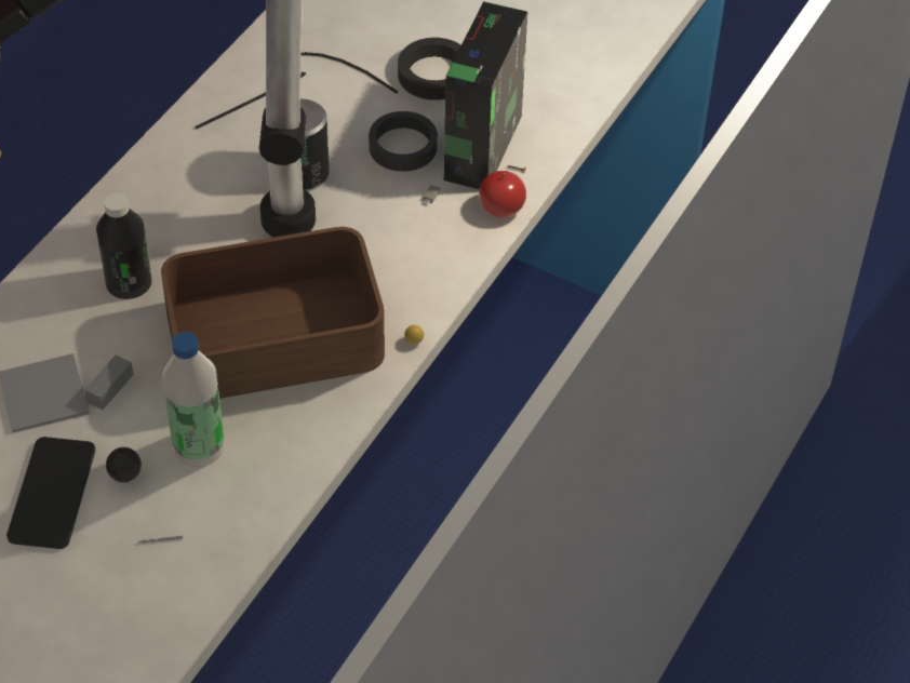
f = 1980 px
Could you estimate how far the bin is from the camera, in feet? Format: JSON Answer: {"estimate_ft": 8.4}
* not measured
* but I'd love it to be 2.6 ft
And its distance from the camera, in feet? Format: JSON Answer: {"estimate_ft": 8.4}
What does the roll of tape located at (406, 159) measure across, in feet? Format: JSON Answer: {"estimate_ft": 0.3}
